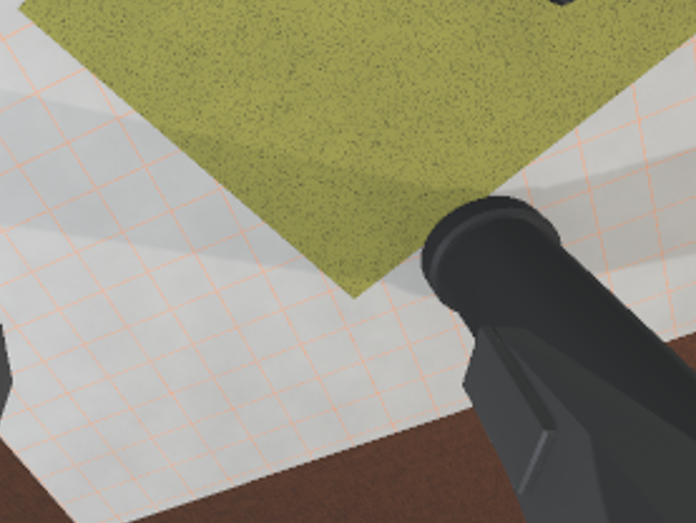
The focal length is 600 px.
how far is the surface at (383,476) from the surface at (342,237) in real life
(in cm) 178.6 cm
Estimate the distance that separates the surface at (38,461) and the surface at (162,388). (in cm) 13.8 cm
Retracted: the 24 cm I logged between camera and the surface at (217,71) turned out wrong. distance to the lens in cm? 35.4 cm
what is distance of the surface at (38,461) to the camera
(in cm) 49.7 cm
